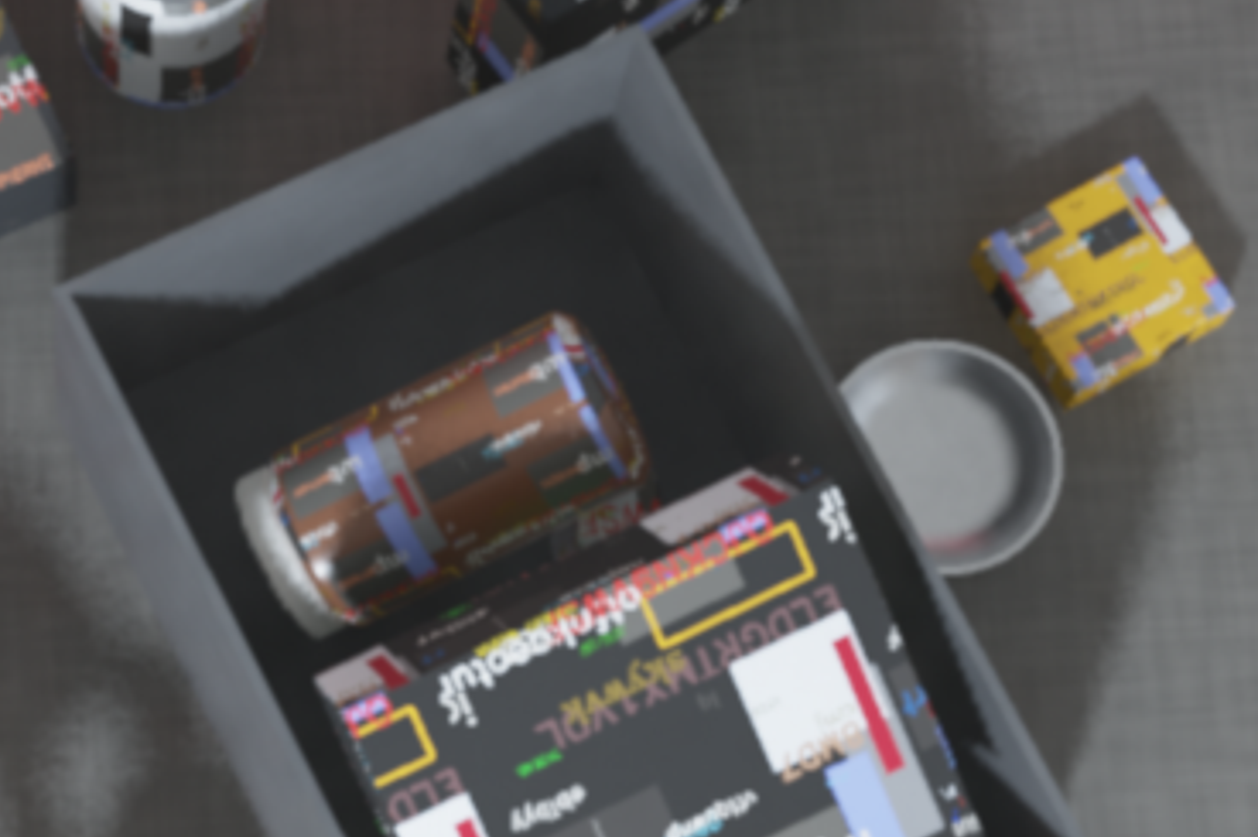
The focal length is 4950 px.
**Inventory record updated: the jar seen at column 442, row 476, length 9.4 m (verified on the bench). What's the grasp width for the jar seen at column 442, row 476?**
0.08 m

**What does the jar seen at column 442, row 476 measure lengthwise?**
It looks closer to 0.16 m, so I'd double-check that 9.4 m.

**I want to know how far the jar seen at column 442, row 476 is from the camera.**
1.95 m

